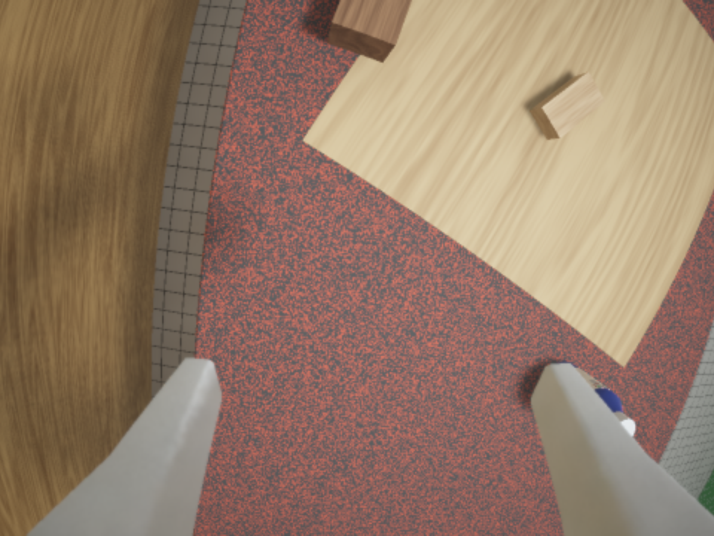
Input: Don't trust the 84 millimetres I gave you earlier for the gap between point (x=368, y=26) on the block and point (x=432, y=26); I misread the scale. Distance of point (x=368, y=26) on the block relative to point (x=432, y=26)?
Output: A string stretched from point (x=368, y=26) on the block to point (x=432, y=26) would measure 73 millimetres.
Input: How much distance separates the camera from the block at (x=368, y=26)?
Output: Seen from the camera, the block at (x=368, y=26) lies at a depth of 236 millimetres.
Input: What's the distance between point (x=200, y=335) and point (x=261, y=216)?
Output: A string stretched from point (x=200, y=335) to point (x=261, y=216) would measure 102 millimetres.
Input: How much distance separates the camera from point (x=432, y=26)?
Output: Point (x=432, y=26) has a depth from the camera of 280 millimetres.
